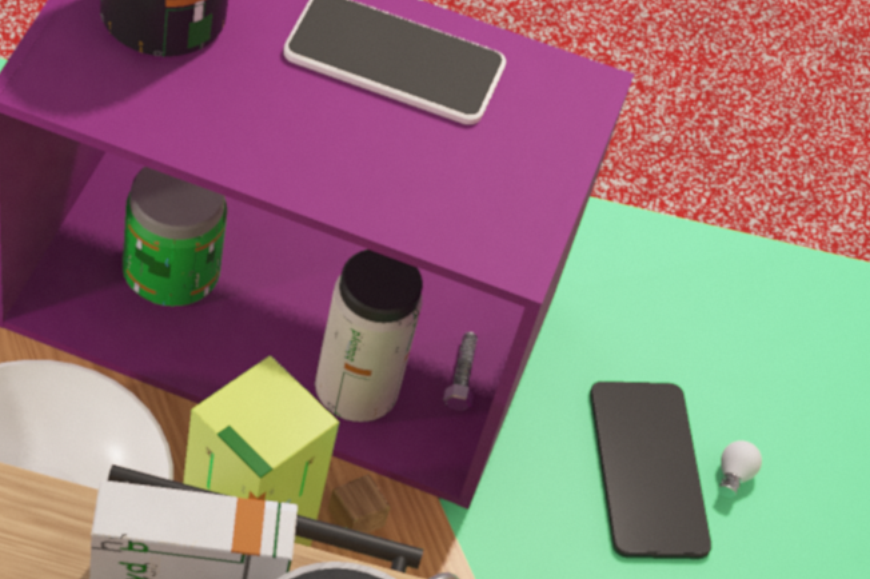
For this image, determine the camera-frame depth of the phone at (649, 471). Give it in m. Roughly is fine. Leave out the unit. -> 1.5
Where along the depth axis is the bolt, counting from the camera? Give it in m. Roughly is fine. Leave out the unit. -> 1.5
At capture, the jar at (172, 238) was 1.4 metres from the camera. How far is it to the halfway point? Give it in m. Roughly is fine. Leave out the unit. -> 0.7
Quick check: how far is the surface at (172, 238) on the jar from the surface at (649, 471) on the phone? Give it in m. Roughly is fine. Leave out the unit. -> 0.4
